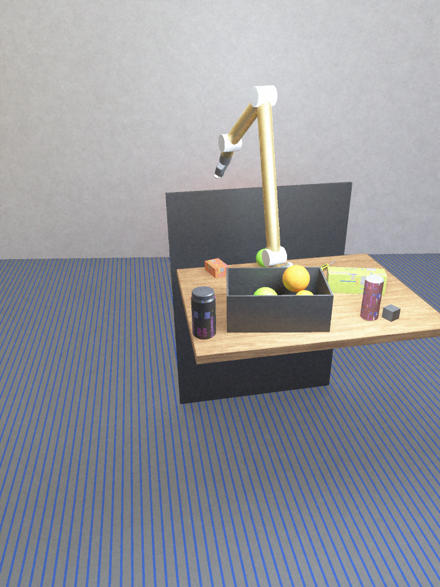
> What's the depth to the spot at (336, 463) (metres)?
1.98 m
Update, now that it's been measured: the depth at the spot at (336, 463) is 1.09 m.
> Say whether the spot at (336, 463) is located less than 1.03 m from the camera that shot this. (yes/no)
no
